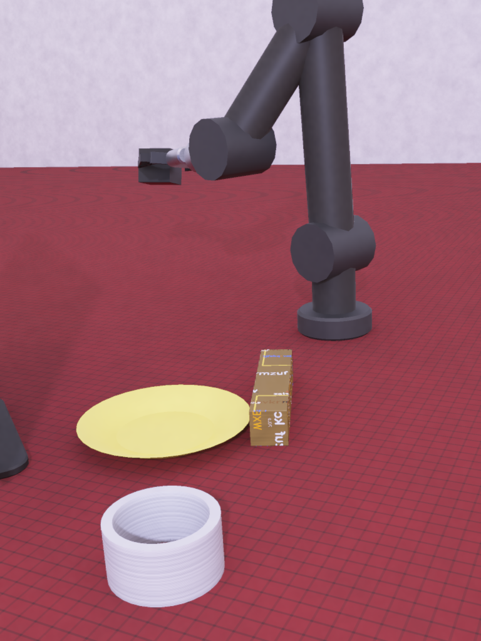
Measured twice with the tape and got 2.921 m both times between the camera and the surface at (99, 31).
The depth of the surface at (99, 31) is 2.921 m.
